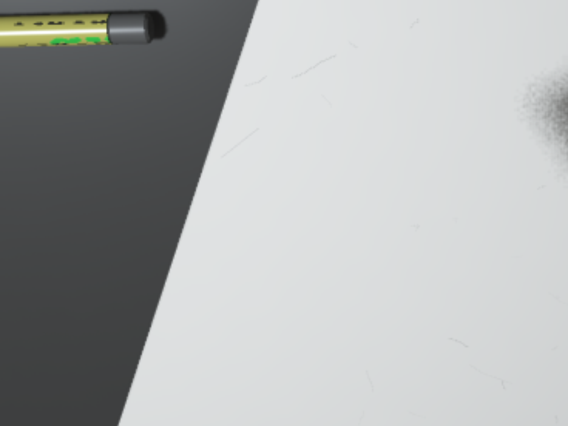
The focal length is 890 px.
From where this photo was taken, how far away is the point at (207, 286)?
0.366 m
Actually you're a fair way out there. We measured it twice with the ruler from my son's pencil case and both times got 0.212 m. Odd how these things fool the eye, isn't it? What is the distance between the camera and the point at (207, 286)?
0.212 m
